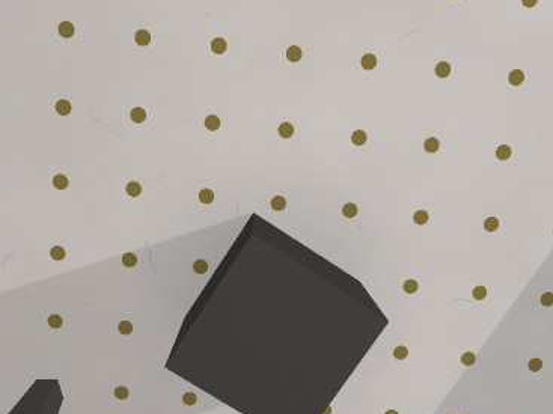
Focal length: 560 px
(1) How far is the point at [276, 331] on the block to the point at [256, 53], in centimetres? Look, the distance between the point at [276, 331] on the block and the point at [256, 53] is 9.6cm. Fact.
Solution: 9.6
